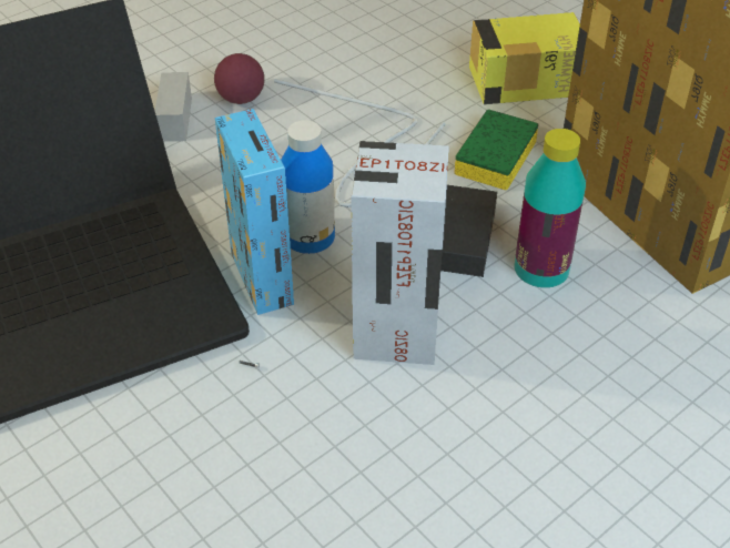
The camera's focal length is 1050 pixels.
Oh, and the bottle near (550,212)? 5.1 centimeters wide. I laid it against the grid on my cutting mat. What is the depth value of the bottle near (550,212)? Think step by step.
Real span = 5.1 cm, as given
Opposite edges: (523, 203), (581, 212)
Apparent span = sqrt((581 - 523)^2 + (212 - 203)^2) = 59 px
Distance from the camera = focal length * real span / apparent span = 1050 * 5.1 / 59 = 90.8 cm
